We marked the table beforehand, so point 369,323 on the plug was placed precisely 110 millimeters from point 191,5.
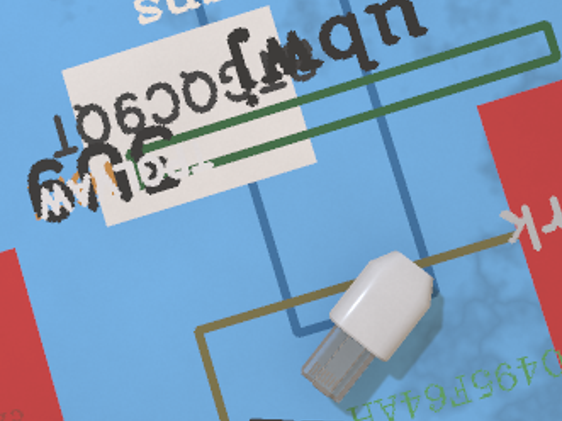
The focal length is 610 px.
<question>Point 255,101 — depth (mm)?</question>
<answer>189 millimeters</answer>
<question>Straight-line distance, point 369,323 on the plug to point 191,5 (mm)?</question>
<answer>110 millimeters</answer>
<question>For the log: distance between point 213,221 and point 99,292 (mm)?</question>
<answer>41 millimeters</answer>
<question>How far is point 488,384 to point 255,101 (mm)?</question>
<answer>110 millimeters</answer>
